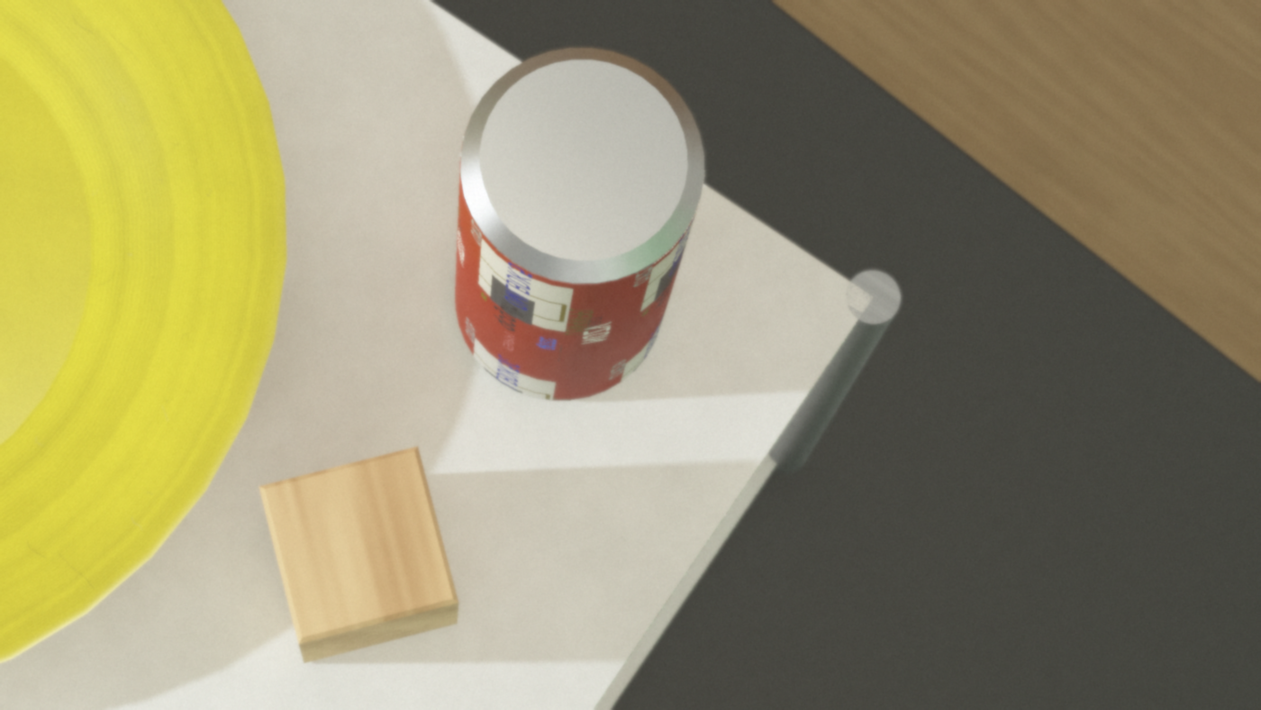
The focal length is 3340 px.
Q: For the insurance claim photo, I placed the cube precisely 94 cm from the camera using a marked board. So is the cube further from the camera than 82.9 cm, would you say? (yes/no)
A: yes
